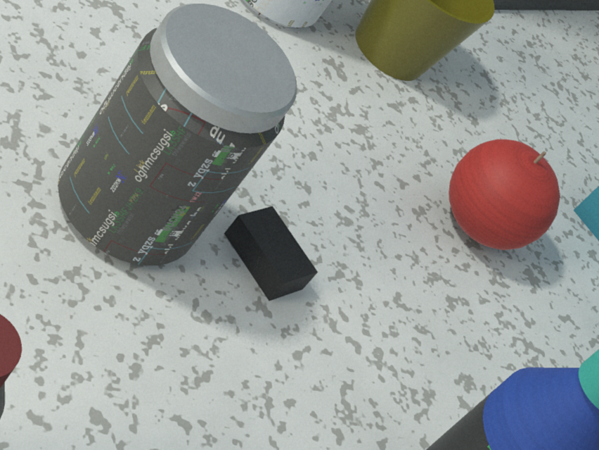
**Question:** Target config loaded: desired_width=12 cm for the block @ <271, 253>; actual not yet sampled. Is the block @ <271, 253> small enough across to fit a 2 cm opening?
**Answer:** No.

